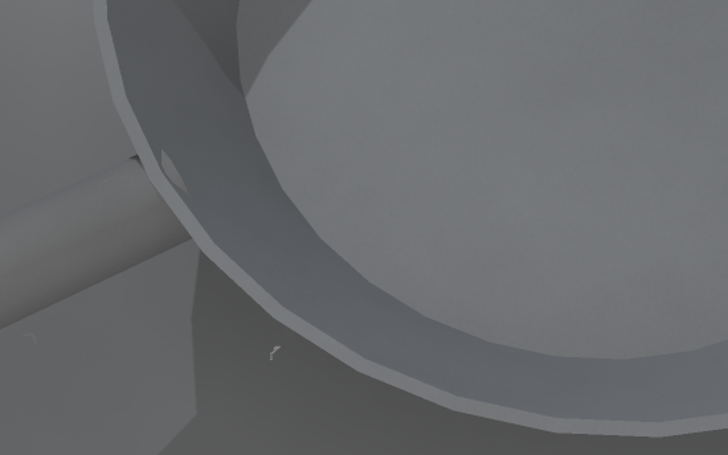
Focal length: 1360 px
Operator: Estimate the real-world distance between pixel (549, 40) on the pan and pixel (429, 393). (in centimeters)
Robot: 11.5 cm.
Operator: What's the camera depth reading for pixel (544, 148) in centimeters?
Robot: 33.7 cm.
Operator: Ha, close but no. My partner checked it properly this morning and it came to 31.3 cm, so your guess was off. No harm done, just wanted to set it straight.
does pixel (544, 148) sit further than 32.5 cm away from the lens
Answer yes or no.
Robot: No.
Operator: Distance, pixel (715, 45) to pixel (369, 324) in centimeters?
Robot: 11.2 cm.
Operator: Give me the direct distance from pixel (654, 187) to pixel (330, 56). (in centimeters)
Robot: 8.3 cm.
